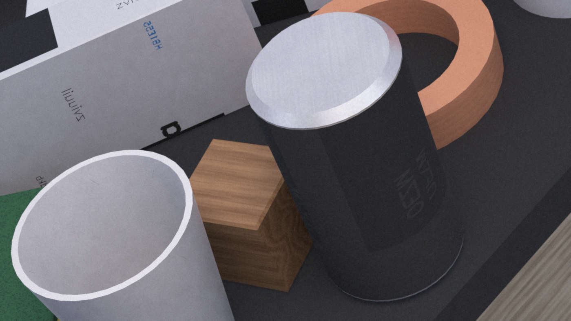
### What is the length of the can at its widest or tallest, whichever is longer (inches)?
5 inches

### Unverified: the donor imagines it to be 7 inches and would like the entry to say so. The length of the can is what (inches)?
5 inches

